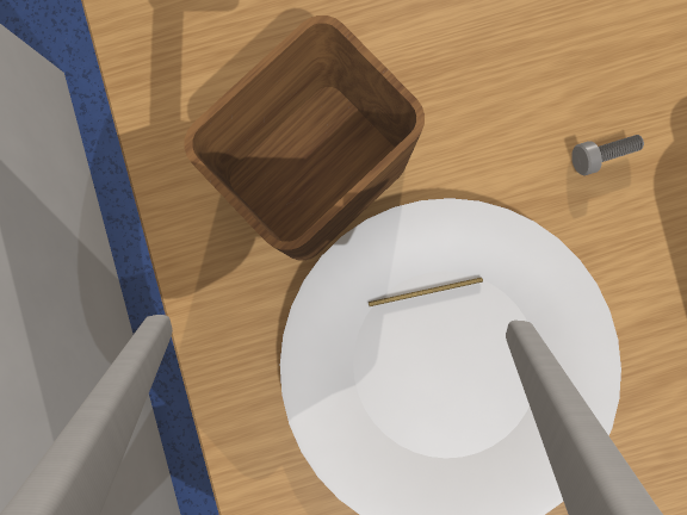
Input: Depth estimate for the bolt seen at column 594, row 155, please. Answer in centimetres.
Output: 26.6
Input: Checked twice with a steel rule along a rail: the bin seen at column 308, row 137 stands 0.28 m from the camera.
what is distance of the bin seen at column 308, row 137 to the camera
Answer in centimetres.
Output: 28
